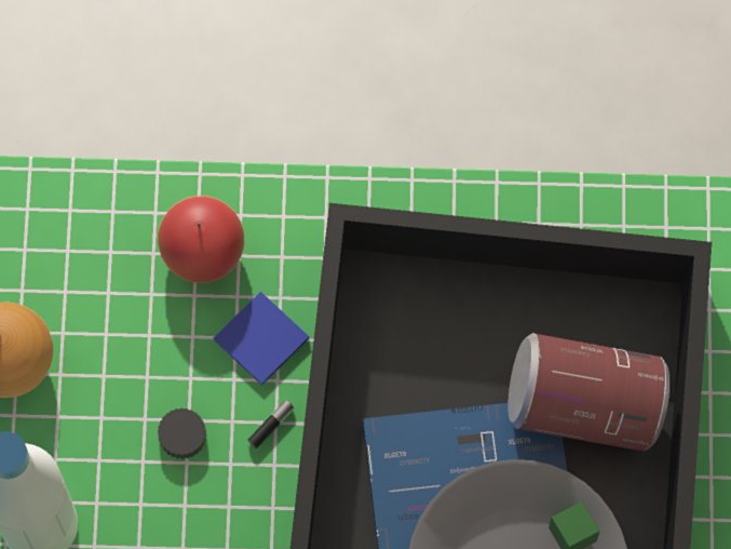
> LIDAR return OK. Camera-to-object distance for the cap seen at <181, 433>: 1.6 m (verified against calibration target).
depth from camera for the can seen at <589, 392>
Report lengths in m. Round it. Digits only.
1.5
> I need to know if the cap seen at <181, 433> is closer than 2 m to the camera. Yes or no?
yes
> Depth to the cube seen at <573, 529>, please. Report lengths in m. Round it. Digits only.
1.5
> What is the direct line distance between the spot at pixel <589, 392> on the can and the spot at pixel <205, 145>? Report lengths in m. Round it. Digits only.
0.8
